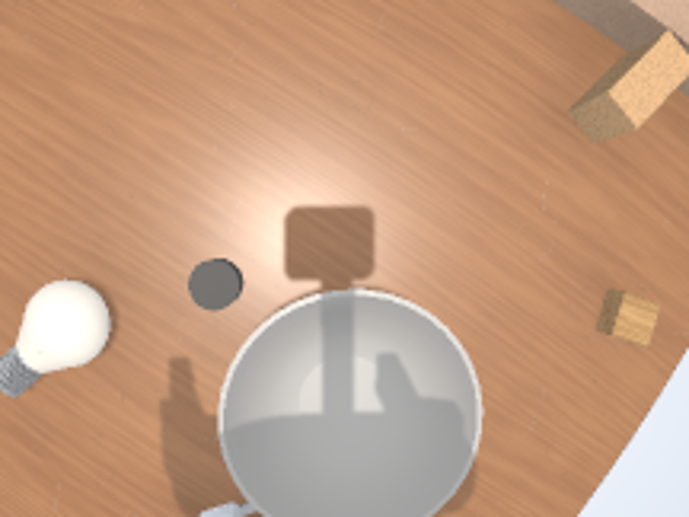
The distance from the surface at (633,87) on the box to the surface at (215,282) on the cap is 26.1 cm.
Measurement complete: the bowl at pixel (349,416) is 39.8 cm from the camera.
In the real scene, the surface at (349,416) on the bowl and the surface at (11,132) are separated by 28.1 cm, point to point.
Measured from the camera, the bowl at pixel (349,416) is 39.8 cm away.
